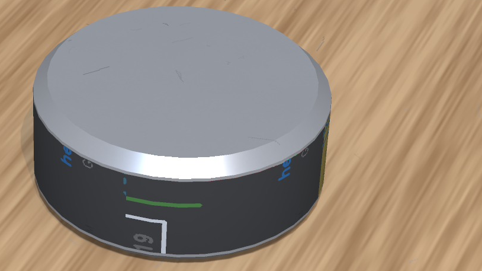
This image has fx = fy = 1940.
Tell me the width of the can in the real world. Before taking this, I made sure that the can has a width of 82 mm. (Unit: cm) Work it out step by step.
Actual size = 8.2 cm (from the question)
So the width is 8.2 cm.
